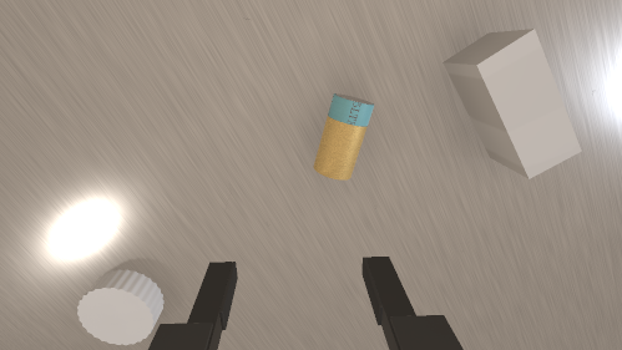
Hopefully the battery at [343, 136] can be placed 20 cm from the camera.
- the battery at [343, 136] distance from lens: 19 cm
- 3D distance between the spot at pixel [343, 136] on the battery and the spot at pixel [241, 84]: 7 cm
